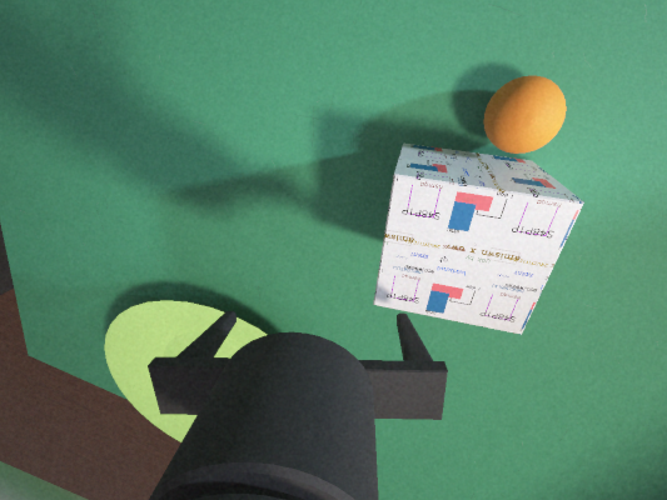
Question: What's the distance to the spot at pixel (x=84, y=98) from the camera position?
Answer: about 25.6 cm

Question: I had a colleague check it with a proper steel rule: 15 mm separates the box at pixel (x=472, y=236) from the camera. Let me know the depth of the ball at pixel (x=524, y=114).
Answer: about 15.3 cm

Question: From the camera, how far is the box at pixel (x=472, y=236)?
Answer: Roughly 14.9 cm. The 15 mm figure must have the wrong number or unit.

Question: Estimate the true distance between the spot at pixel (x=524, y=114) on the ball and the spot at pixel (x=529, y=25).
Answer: about 5.7 cm

